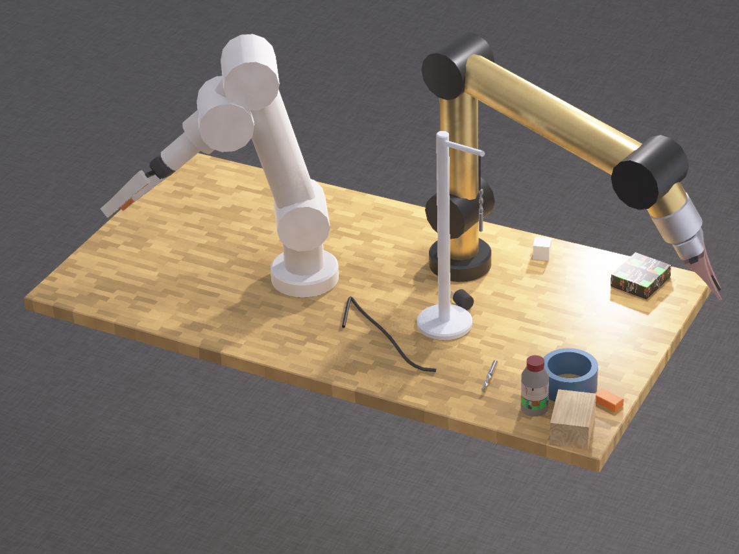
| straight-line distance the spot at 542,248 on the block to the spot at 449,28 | 2.81 meters. |
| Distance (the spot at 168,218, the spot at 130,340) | 1.2 meters. |
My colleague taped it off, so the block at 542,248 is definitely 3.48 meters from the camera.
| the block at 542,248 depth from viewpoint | 3.48 meters. |
